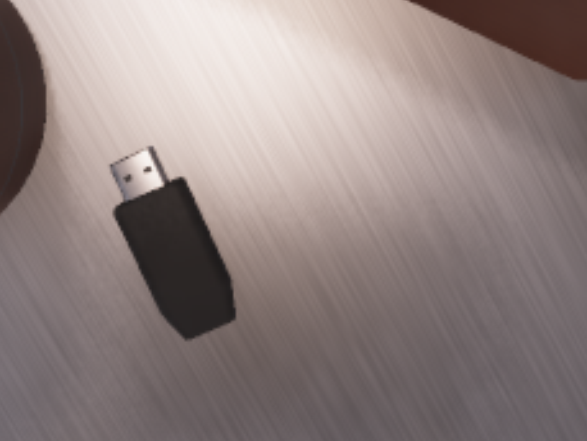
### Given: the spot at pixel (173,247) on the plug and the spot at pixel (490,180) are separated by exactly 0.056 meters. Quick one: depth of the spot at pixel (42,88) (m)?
approx. 0.141 meters

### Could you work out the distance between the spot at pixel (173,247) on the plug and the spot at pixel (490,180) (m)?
0.056 meters

